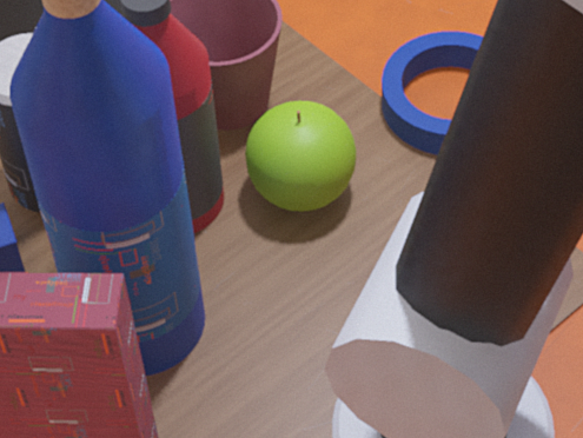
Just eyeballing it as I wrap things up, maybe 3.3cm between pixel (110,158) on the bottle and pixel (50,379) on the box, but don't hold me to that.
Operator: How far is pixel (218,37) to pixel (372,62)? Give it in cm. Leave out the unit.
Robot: 12.2
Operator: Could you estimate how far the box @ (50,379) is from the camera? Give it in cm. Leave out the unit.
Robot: 80.3
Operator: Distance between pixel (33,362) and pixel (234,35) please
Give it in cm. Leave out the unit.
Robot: 38.7
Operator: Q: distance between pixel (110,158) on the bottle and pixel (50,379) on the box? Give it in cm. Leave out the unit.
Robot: 12.6
